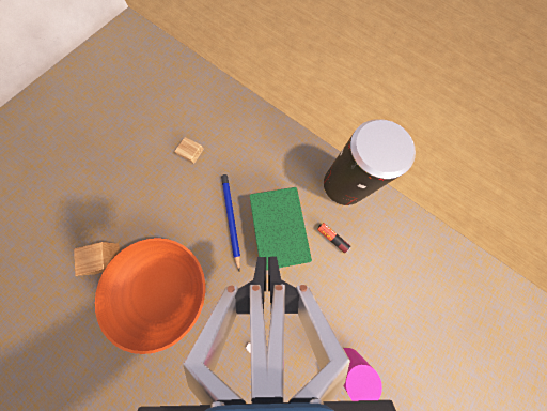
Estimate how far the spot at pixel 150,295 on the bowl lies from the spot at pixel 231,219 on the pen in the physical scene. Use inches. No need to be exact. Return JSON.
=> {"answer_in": 6}
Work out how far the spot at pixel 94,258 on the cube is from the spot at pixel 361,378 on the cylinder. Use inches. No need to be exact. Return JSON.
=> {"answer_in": 13}
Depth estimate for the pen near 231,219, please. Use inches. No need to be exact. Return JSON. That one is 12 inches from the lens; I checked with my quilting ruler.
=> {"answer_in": 12}
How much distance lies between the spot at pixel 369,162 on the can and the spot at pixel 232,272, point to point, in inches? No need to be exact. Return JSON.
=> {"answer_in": 9}
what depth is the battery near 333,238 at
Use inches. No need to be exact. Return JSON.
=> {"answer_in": 12}
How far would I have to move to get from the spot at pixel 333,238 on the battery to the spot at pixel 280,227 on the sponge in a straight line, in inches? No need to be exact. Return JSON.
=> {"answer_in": 3}
